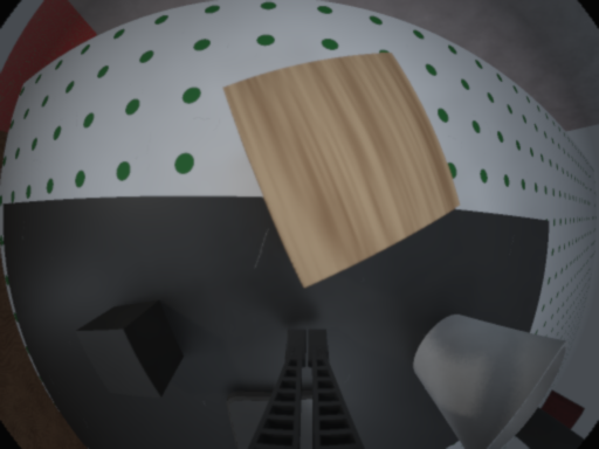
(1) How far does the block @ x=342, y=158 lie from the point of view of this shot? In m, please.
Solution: 0.054 meters
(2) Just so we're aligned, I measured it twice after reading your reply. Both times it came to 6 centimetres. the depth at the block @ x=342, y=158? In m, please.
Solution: 0.06 meters
